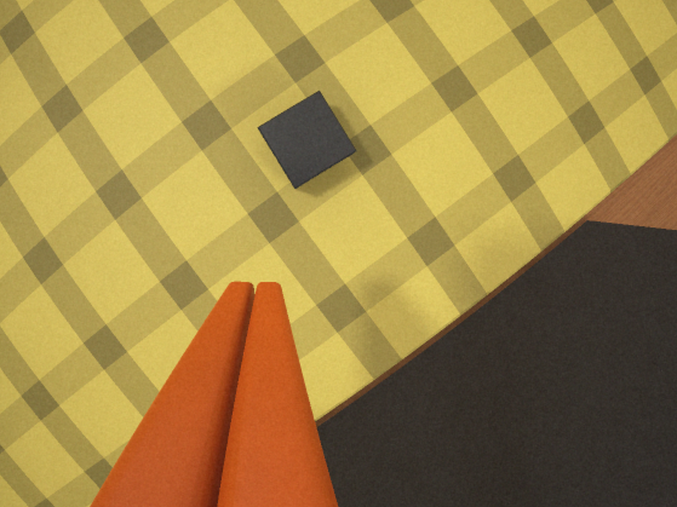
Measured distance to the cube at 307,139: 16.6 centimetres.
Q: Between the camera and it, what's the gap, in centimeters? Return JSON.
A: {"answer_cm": 16.6}
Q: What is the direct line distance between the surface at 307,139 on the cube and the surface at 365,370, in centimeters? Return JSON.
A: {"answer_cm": 9.3}
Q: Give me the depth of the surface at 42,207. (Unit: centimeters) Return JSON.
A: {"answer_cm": 18.3}
